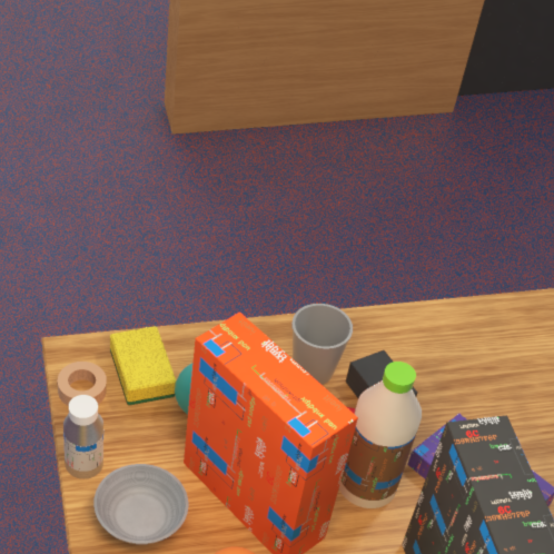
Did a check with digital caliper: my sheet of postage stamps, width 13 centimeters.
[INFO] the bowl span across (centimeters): 9.8
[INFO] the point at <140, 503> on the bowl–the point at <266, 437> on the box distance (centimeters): 20.1
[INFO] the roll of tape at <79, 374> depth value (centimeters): 138.8
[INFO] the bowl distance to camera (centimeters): 128.3
